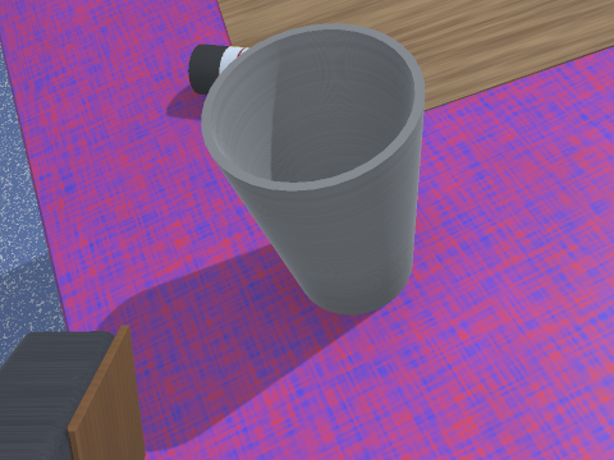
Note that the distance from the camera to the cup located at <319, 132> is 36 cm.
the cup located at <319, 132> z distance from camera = 36 cm.
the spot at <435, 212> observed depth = 40.7 cm.
